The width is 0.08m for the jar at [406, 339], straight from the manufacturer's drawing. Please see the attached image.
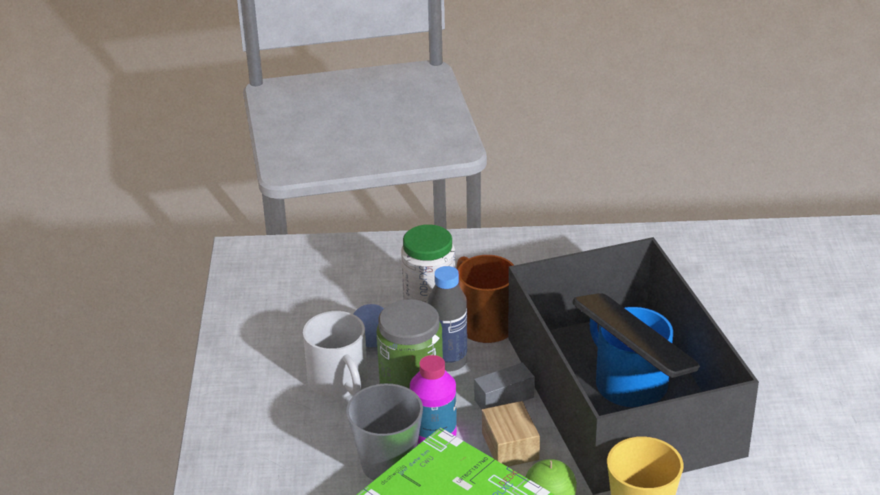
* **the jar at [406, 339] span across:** 0.08m.
